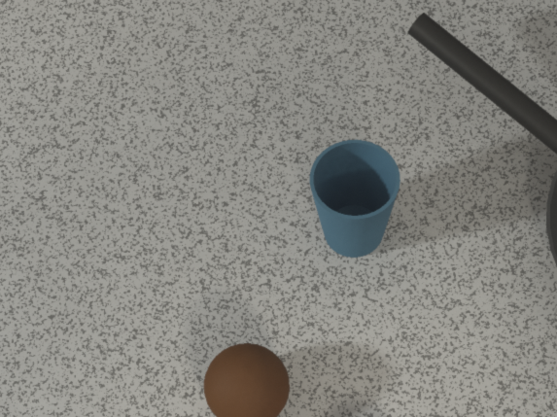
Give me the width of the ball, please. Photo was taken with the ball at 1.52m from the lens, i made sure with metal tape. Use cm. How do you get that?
Distance from the camera = 152.0 cm (from the question)
Endpoints: (216, 416), (276, 356)
Apparent span = √((276 − 216)² + (416 − 356)²) = 85 px
Focal length ≈ 1630 px
Actual span = distance from the camera × apparent span / focal length = 152.0 × 85 / 1630 = 7.9 cm
